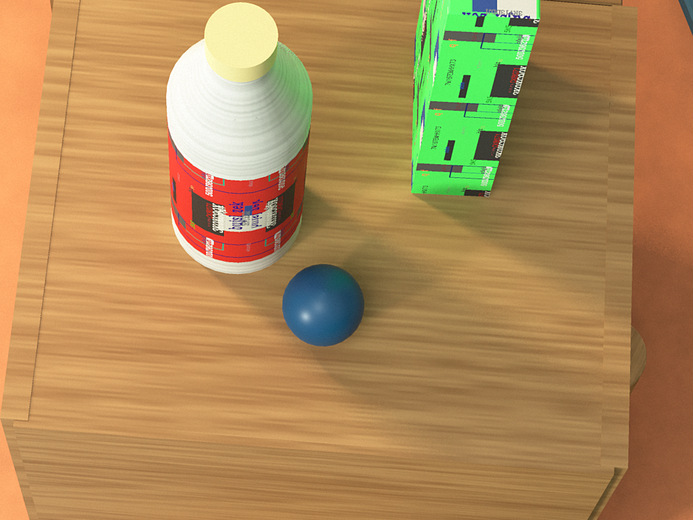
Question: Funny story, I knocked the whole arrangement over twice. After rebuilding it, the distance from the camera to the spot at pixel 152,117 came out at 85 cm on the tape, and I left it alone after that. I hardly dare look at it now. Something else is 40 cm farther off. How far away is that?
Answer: 125 cm

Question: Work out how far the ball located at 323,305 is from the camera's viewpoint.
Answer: roughly 79.5 cm

